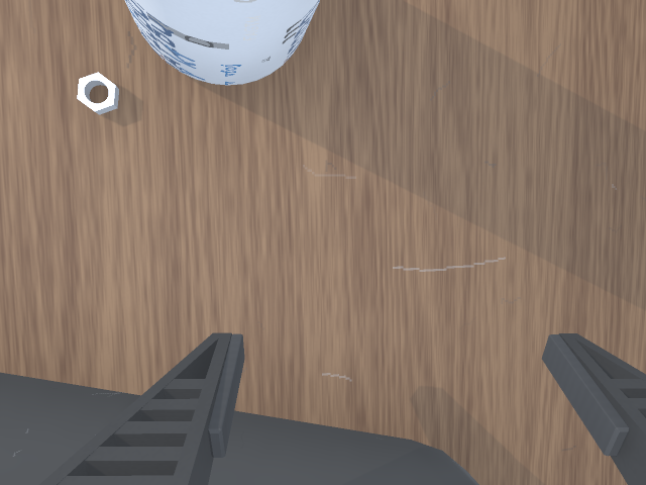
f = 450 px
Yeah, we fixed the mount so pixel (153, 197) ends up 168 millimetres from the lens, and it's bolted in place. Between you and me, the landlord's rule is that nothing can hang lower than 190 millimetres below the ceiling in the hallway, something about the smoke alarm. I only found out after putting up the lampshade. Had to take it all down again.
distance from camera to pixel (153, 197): 168 millimetres.
